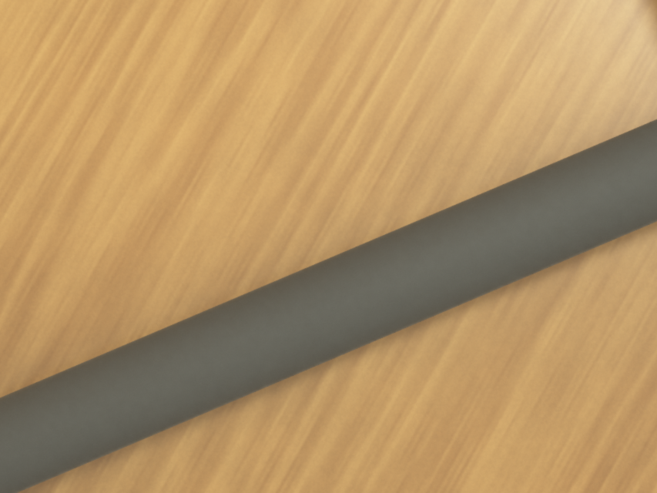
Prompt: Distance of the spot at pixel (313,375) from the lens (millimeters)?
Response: 514 millimetres

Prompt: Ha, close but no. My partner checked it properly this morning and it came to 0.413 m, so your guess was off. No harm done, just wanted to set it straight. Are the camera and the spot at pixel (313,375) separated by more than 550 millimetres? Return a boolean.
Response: false

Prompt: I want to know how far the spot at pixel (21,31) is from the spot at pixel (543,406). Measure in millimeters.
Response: 141 millimetres

